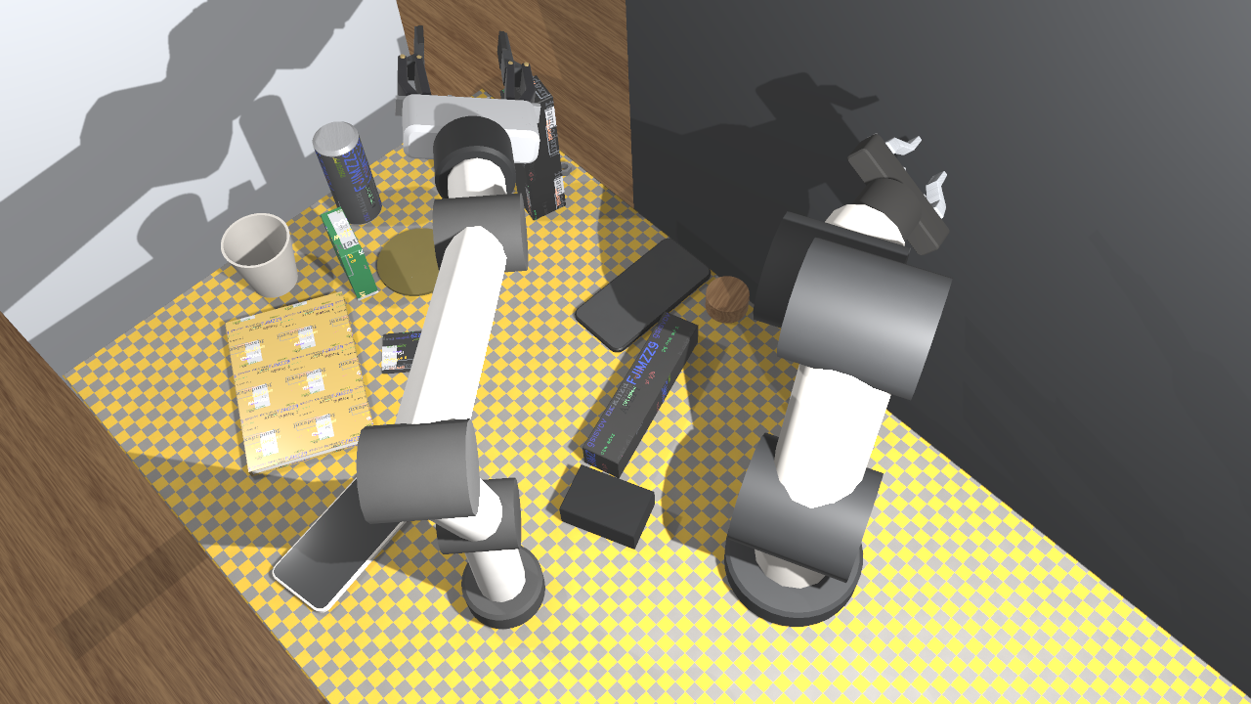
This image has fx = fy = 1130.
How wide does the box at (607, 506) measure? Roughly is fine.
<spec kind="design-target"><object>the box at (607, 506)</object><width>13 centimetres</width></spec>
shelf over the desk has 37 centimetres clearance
Approx. 6 centimetres.
